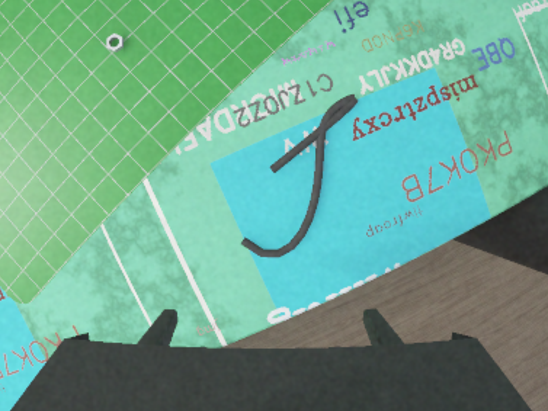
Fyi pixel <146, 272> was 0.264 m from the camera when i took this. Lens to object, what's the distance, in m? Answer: 0.264 m.
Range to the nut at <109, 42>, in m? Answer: Approx. 0.246 m.
